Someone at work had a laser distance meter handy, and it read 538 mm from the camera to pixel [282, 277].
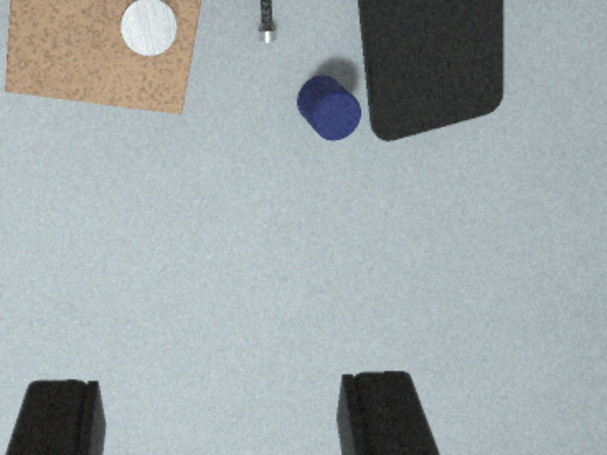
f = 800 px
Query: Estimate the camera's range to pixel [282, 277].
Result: 538 mm
